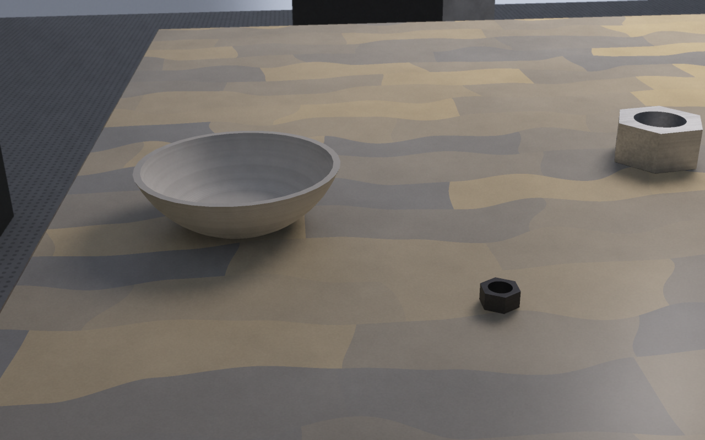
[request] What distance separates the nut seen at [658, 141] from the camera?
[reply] 16.4 inches from the camera.
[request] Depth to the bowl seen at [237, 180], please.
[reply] Roughly 16 inches from the viewpoint.
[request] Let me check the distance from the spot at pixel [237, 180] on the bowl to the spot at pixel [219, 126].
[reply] Roughly 3.9 inches.
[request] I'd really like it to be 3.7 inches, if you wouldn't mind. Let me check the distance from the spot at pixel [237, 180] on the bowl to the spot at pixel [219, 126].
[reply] My estimate is 3.9 inches.
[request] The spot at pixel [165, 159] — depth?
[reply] Looks like 15.4 inches.
